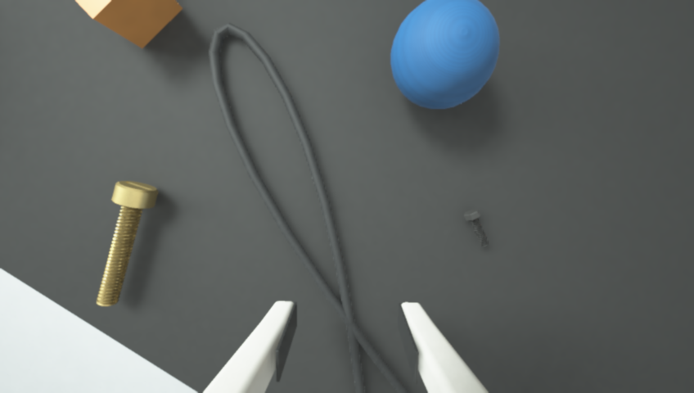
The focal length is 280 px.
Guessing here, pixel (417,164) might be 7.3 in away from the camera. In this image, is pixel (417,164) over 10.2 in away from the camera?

No

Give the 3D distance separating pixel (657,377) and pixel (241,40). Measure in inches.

Approximately 13.1 in

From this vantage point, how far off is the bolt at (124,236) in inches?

Approximately 6 in

